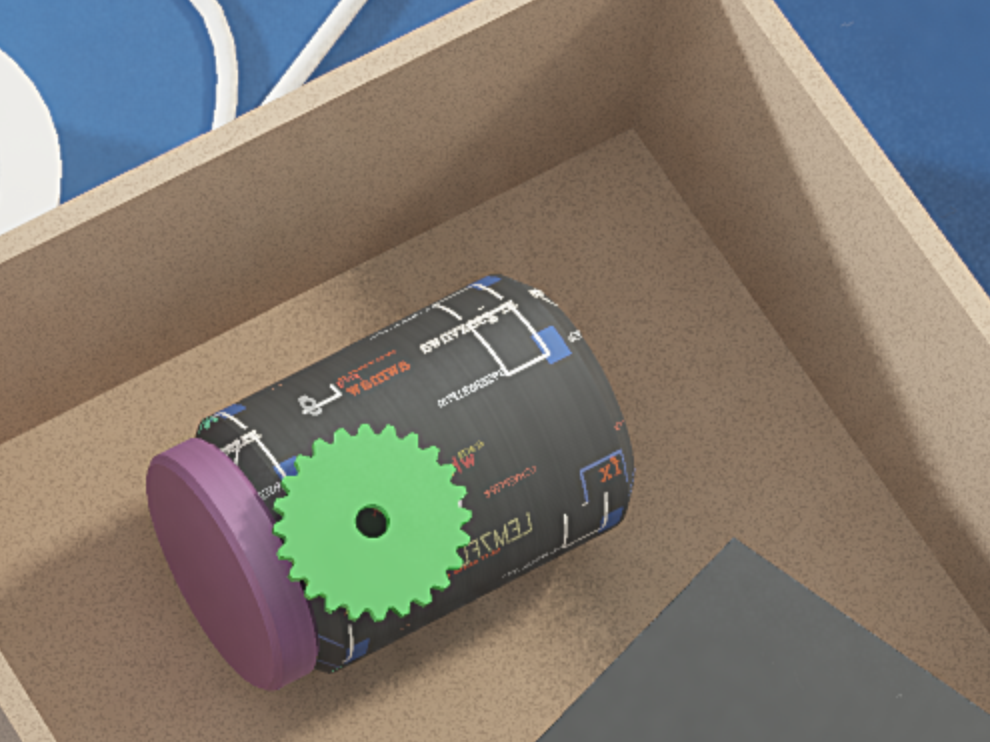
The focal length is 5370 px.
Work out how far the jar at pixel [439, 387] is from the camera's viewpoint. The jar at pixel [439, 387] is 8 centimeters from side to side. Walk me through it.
True size = 8.0 cm (given)
Edges: (329, 357), (456, 609)
Size in pixels = sqrt((456 - 329)^2 + (609 - 357)^2) = 282 px
Distance from the camera = focal length * true size / size in pixels = 5370 * 8.0 / 282 = 152.3 cm
